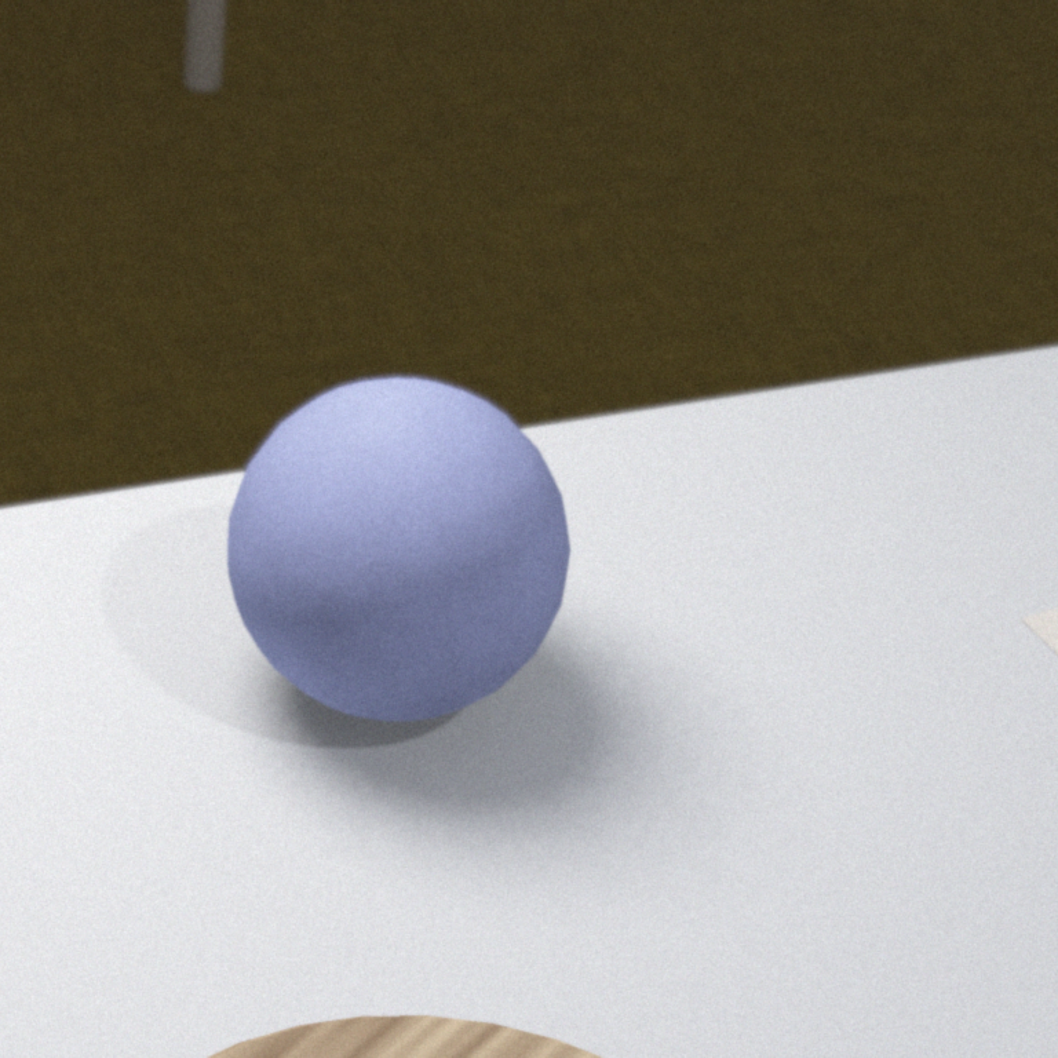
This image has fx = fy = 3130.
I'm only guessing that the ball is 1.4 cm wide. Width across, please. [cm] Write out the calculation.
Depth ≈ 50.8 cm
Edges: (227, 549), (569, 549)
Size in the image = 569 - 227 = 342 px
Actual size = depth * size in the image / focal length = 50.8 * 342 / 3130 = 5.6 cm
